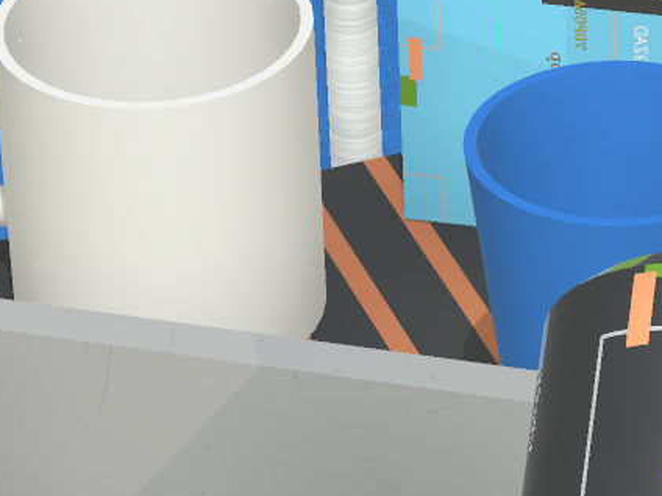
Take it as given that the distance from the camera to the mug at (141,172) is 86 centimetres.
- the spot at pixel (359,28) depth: 197.8 centimetres
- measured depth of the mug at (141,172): 86 centimetres
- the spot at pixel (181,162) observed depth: 85.9 centimetres
